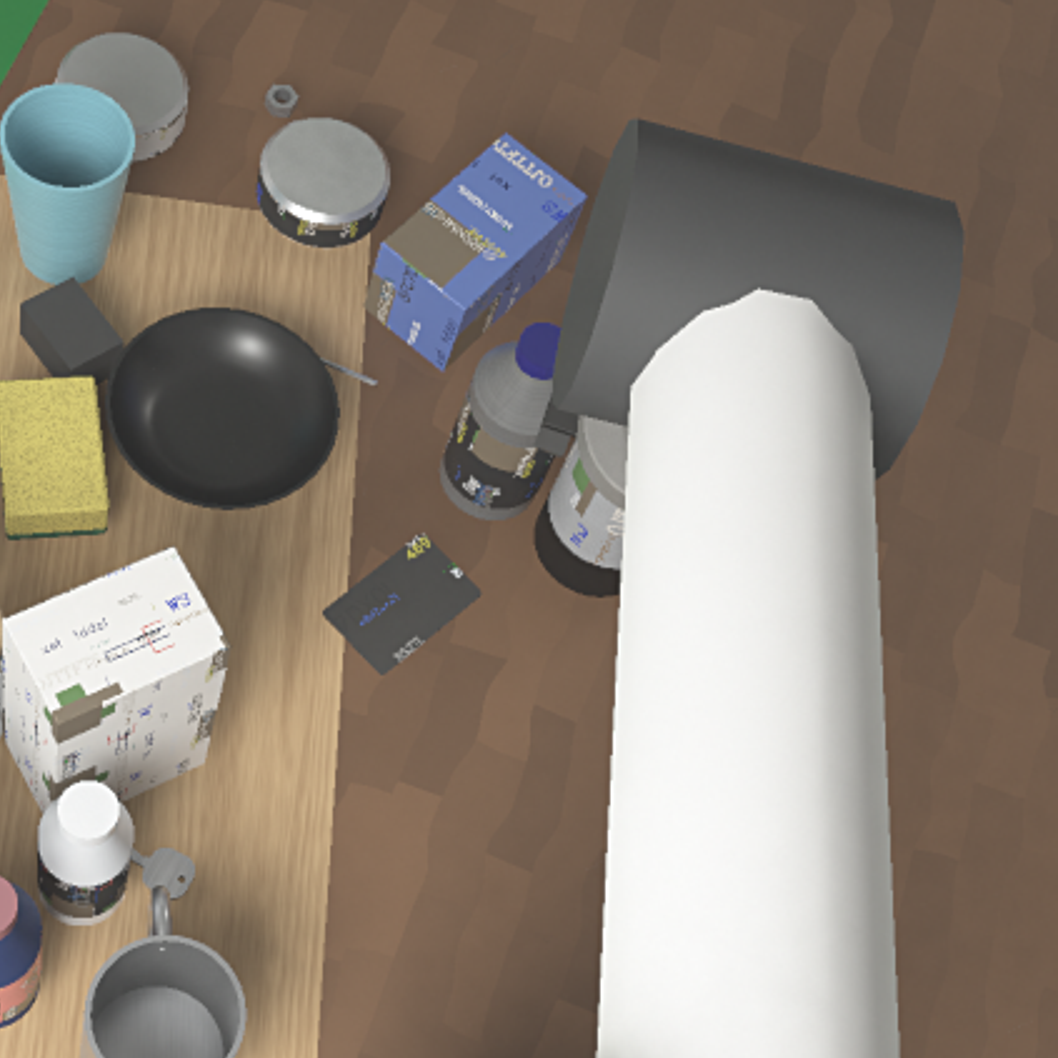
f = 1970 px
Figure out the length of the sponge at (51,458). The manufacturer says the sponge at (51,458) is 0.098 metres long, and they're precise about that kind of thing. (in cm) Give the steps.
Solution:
Physical span = 9.8 cm (your figure)
There's nothing to calculate: the length is 9.8 cm.
